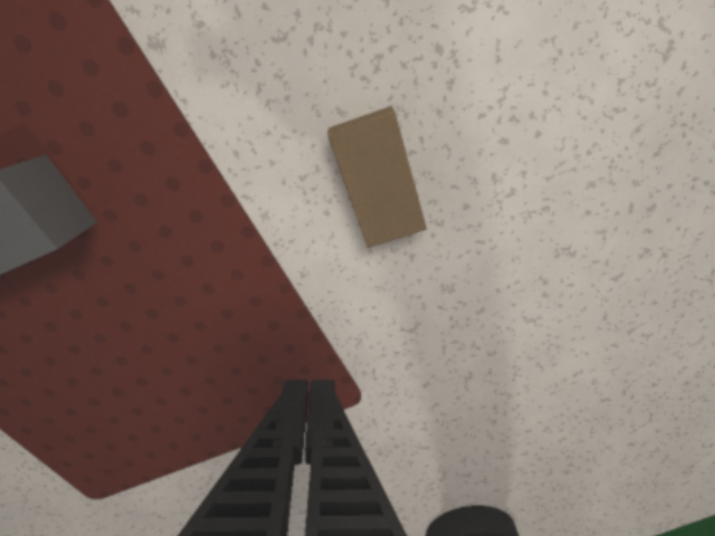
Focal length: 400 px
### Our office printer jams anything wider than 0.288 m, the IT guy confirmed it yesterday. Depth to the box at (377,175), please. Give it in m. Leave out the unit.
0.216

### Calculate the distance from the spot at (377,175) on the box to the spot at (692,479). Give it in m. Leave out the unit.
0.423

